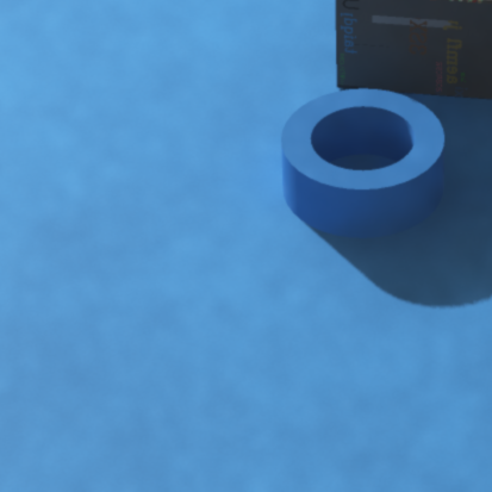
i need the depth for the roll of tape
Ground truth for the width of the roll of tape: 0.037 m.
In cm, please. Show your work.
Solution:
Actual size ≈ 3.7 cm (as stated)
Edge pixels: (282, 163), (443, 163)
Size in pixels = 443 − 282 = 161 px
Focal length ≈ 2760 px
Depth = focal length × actual size ÷ size in pixels = 2760 × 3.7 ÷ 161 = 63.4 cm
